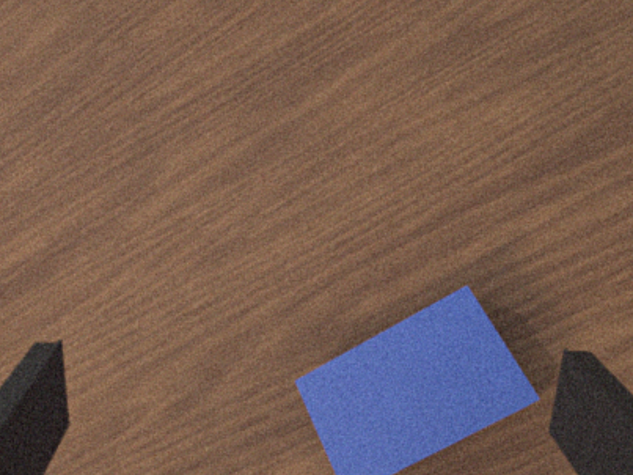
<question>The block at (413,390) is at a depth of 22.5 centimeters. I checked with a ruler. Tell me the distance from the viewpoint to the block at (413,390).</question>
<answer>22.5 centimeters.</answer>
